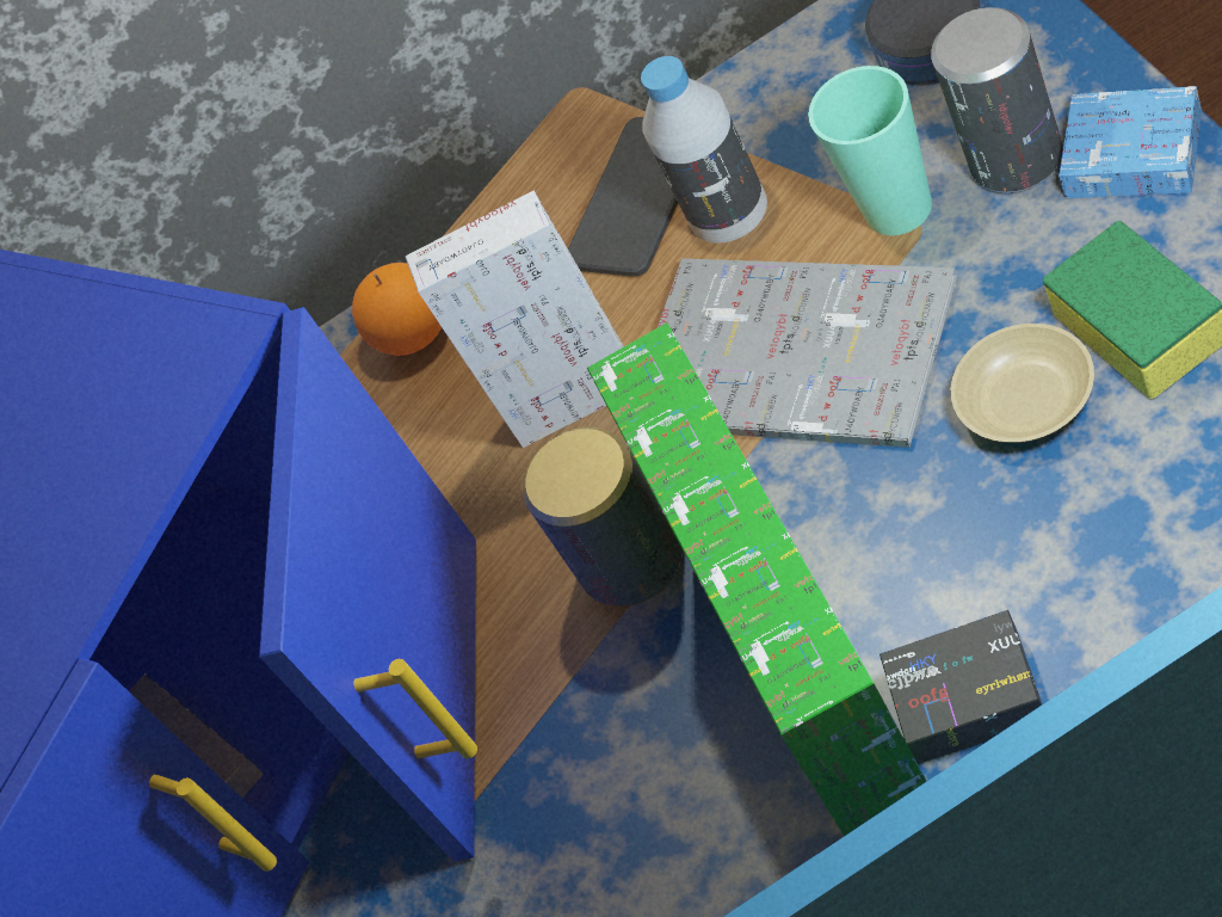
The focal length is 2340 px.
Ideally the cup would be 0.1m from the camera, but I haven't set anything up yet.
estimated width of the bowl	0.1m
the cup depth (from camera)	1.6m
